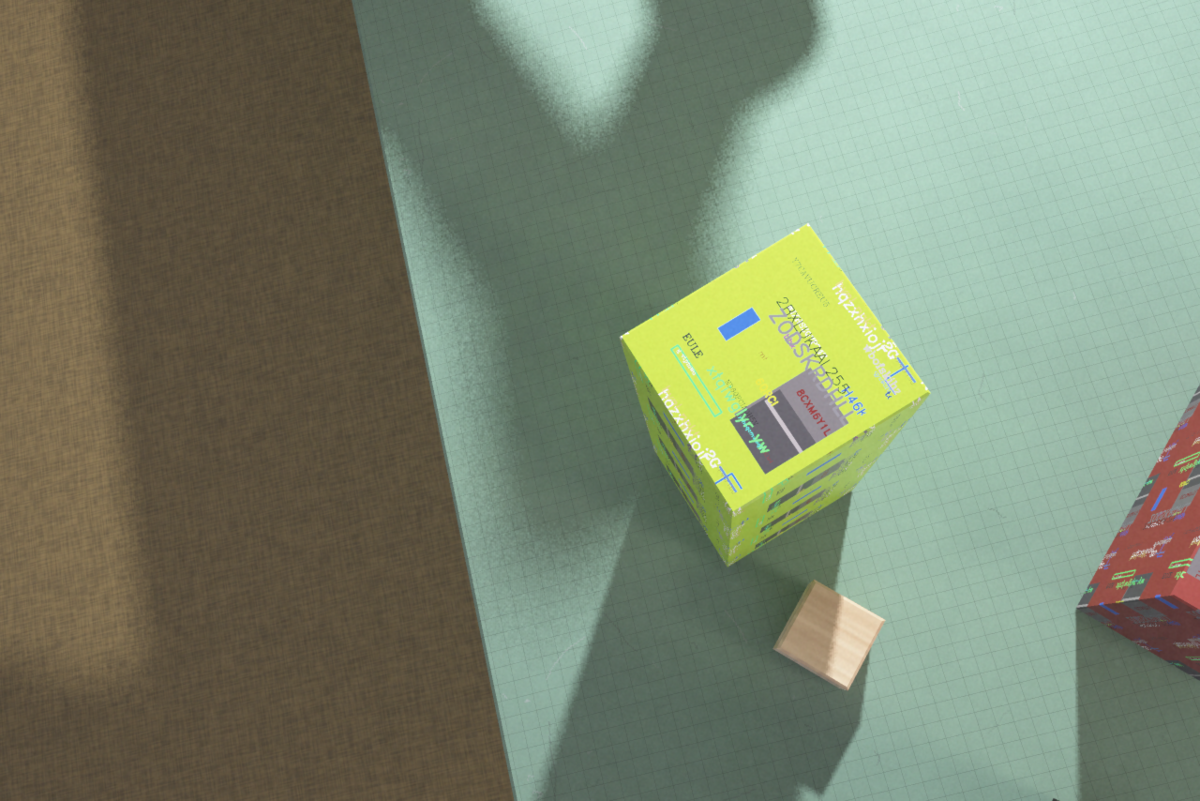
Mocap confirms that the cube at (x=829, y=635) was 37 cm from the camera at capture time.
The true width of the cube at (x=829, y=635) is 2.9 cm.
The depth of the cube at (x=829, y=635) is 37 cm.
